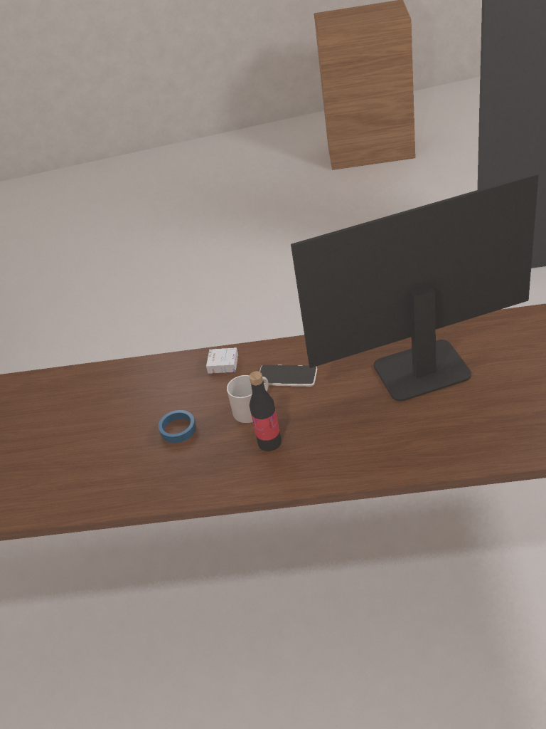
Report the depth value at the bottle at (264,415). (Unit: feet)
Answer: 6.6 feet
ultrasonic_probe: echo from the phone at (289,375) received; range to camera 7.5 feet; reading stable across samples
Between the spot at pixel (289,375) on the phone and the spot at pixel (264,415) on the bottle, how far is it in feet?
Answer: 1 foot
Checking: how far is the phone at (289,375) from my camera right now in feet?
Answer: 7.5 feet
